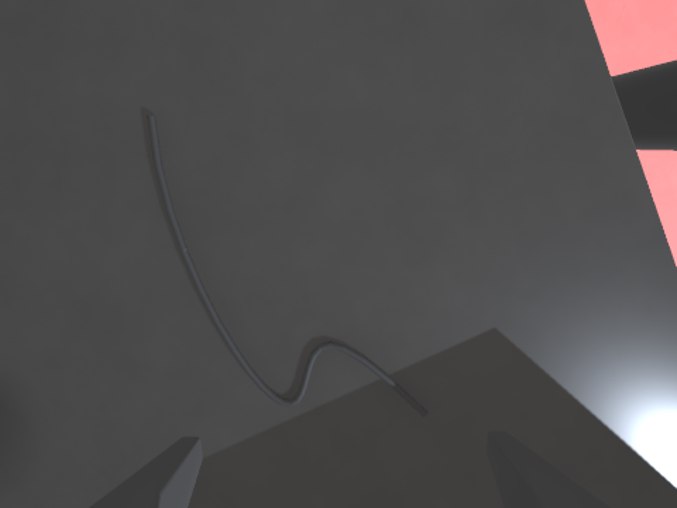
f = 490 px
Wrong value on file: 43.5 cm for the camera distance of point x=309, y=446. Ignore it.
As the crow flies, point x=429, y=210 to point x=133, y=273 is 26.4 cm.
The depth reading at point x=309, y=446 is 47.1 cm.
